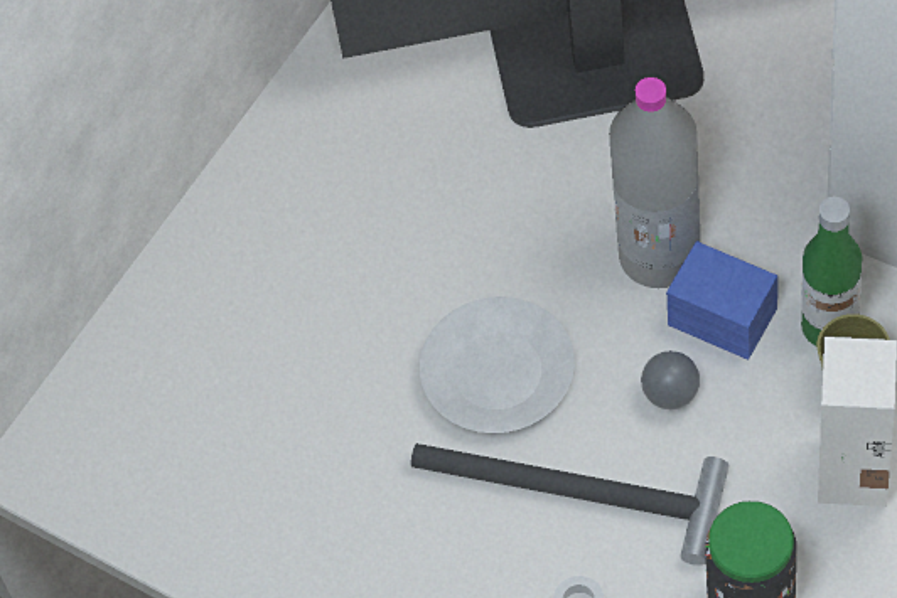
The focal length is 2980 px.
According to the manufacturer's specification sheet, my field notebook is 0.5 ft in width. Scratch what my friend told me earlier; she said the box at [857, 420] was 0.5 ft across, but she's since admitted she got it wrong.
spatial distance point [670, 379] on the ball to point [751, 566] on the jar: 0.9 ft
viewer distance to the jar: 9.3 ft
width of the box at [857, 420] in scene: 0.2 ft
